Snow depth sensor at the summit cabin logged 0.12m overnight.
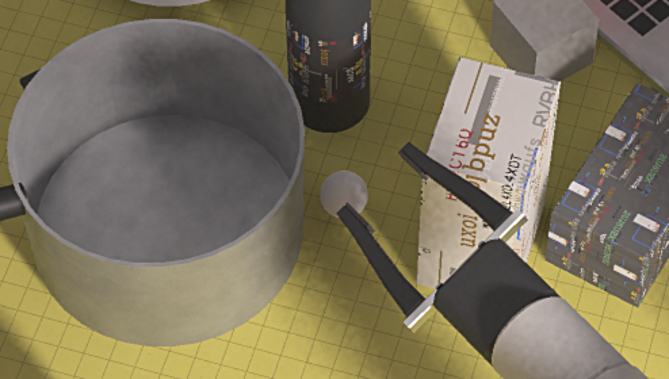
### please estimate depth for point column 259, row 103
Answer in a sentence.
It's 1.64m away.

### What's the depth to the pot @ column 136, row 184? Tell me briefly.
Depth: 1.67m.

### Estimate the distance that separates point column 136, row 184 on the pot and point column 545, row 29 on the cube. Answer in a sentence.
I get 0.32m.

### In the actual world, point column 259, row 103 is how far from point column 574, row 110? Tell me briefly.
About 0.24m apart.

